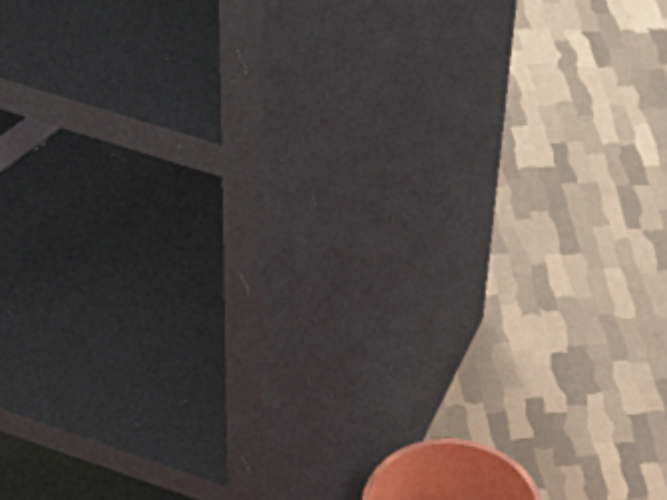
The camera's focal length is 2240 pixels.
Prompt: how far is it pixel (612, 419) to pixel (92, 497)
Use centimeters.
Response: 27.9

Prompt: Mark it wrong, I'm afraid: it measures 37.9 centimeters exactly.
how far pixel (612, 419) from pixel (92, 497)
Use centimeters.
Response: 37.9

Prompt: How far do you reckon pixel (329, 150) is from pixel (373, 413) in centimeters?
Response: 32.3

